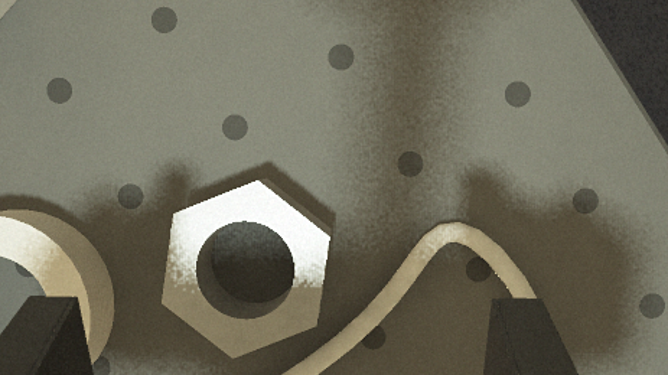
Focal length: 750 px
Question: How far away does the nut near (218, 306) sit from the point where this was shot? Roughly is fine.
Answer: 0.19 m

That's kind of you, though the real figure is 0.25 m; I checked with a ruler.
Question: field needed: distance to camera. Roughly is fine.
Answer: 0.25 m

